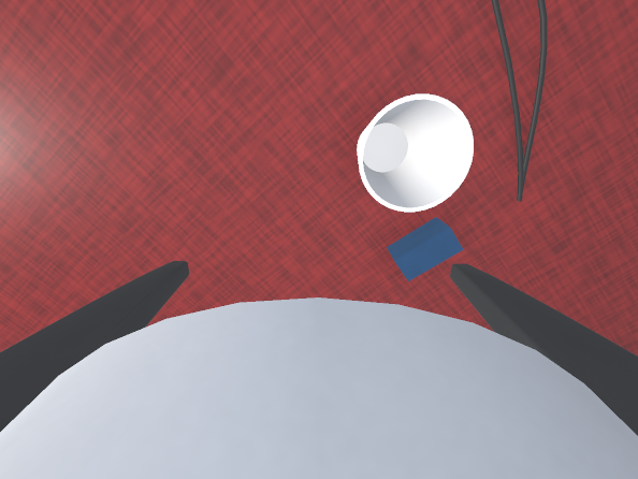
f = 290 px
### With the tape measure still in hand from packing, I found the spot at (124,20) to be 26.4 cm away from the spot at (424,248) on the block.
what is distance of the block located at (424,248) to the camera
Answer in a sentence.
Seen from the camera, the block located at (424,248) lies at a depth of 22.4 cm.

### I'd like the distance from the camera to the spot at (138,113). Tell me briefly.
The spot at (138,113) sits 21.7 cm from the camera.

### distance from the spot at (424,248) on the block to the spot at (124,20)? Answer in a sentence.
The vector from the spot at (424,248) on the block to the spot at (124,20) has a length of 26.4 cm.

